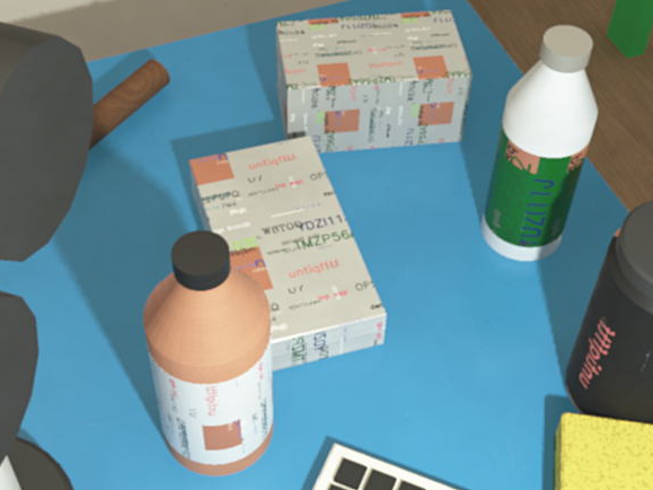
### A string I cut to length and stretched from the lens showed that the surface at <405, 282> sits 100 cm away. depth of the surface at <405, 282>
100 cm

